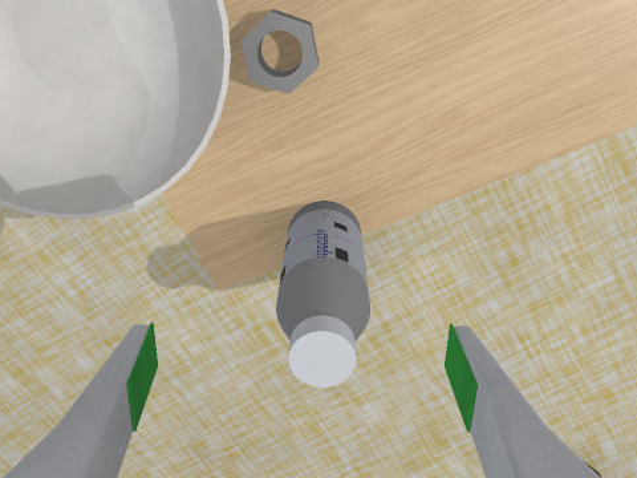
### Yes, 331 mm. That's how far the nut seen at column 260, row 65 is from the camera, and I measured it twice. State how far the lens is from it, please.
The nut seen at column 260, row 65 has a depth from the camera of 331 mm.

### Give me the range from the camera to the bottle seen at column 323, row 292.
The depth of the bottle seen at column 323, row 292 is 286 mm.

